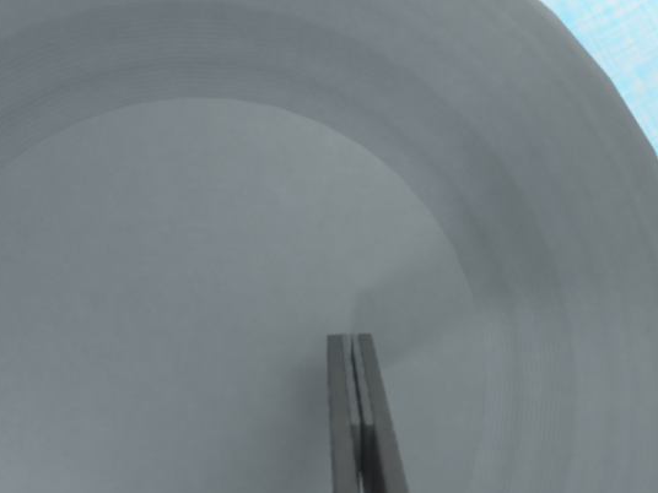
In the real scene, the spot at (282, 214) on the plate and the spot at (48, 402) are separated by 7.1 cm, point to point.
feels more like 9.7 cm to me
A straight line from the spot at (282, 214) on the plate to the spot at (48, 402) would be 7.1 cm long.
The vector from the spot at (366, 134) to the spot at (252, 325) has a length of 5.9 cm.
